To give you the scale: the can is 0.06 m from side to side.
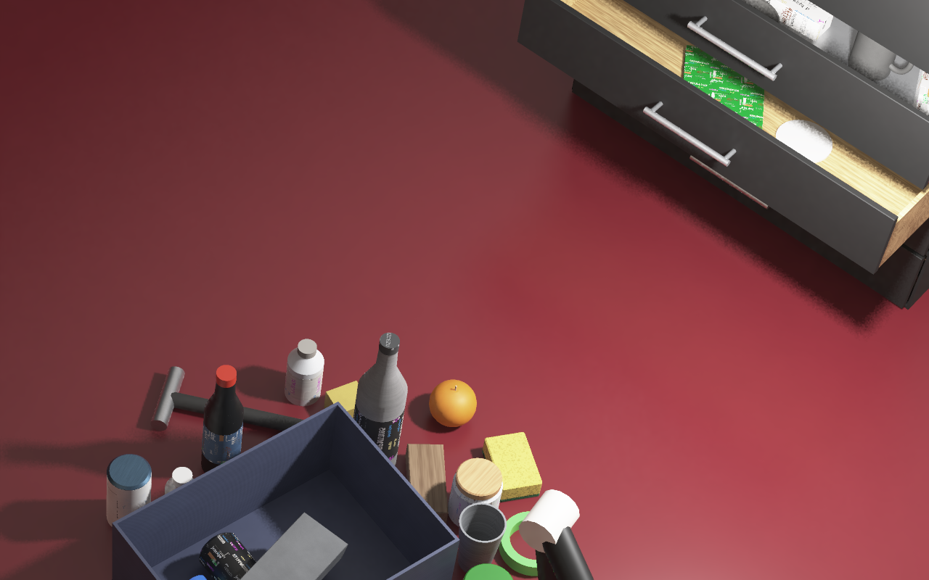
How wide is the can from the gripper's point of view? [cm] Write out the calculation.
Actual size ≈ 6.0 cm (given)
There's nothing to calculate: the width is 6.0 cm.
